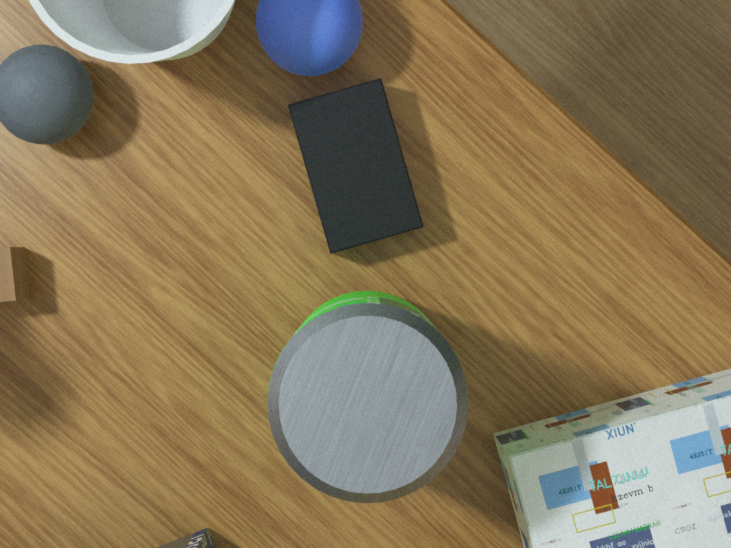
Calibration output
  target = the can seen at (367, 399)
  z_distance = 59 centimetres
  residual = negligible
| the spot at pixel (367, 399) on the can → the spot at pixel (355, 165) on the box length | 18.1 centimetres |
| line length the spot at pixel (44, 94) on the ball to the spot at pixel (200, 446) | 21.9 centimetres |
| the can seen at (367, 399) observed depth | 59 centimetres |
